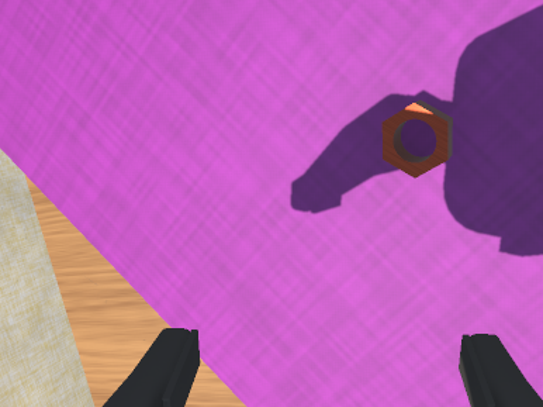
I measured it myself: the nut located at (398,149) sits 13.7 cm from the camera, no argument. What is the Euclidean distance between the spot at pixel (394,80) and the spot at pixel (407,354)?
about 7.4 cm
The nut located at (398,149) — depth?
13.7 cm
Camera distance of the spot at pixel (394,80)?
about 13.9 cm
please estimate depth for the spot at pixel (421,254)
about 14.7 cm
